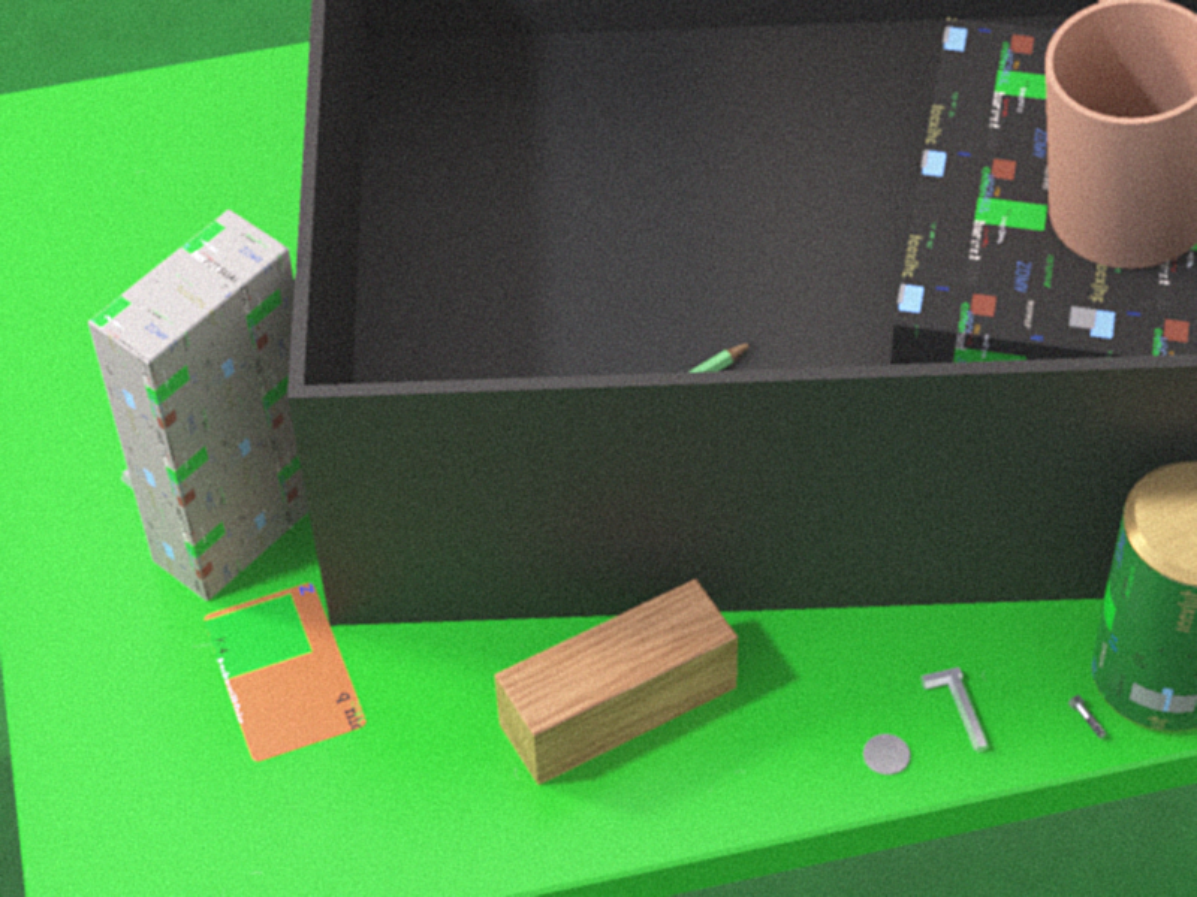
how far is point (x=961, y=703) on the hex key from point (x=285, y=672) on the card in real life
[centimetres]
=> 31.1
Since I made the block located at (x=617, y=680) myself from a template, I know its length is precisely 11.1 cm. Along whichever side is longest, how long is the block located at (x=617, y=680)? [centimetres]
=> 11.1
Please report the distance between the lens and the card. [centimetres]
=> 122.8
